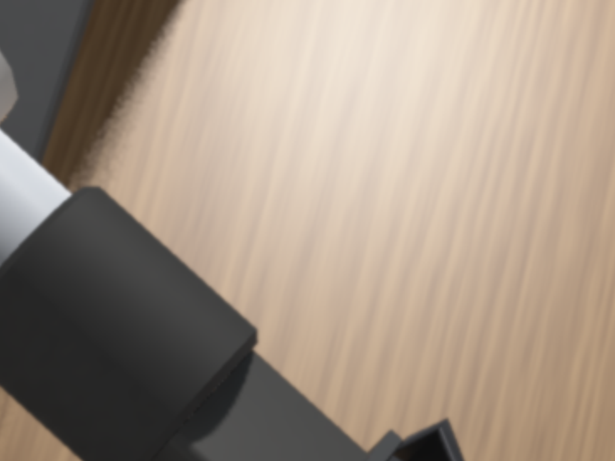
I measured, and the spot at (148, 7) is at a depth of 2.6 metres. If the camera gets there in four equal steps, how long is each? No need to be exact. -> 0.65 metres.
